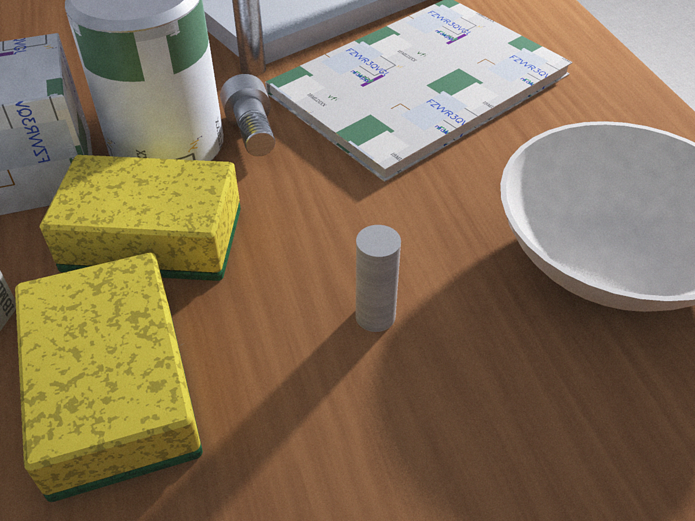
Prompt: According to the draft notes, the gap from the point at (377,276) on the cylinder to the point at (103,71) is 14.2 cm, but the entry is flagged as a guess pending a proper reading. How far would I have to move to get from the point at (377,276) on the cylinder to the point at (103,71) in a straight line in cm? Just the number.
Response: 19.3

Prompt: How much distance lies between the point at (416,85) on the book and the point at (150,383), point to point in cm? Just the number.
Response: 29.4

